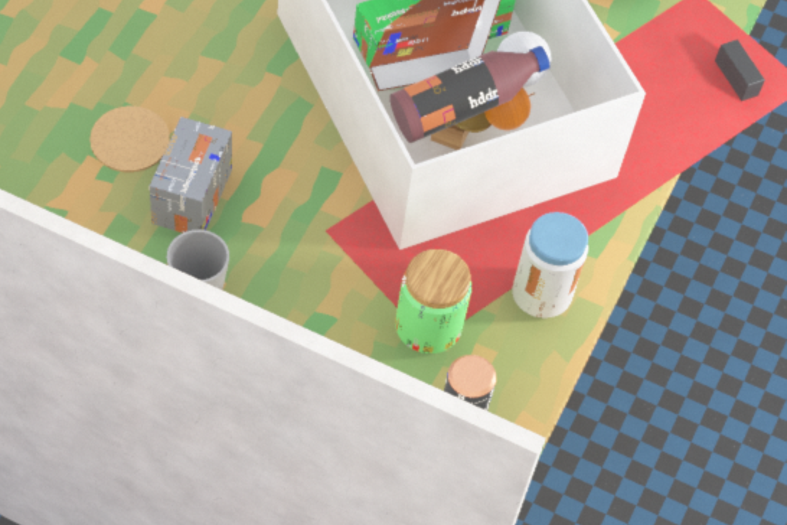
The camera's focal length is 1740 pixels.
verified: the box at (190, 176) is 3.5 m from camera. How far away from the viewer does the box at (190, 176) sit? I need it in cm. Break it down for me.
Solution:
Depth ≈ 350.0 cm (from the question)
Answer: 350.0 cm
